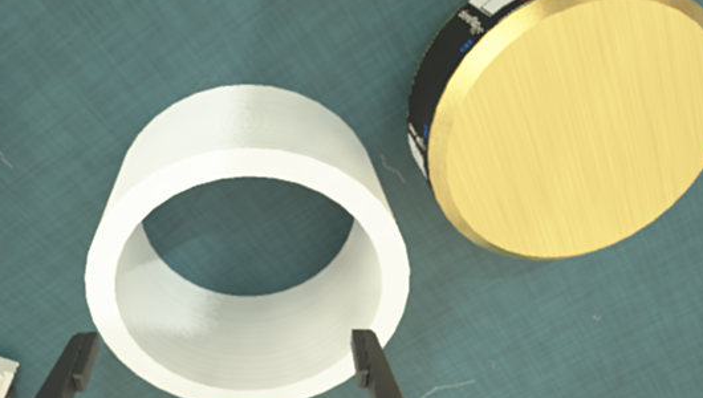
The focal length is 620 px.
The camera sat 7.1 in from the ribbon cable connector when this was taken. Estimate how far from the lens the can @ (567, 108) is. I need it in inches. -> around 6.9 in
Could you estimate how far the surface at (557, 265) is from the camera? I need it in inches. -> around 9.7 in
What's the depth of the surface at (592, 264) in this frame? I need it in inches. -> around 9.8 in
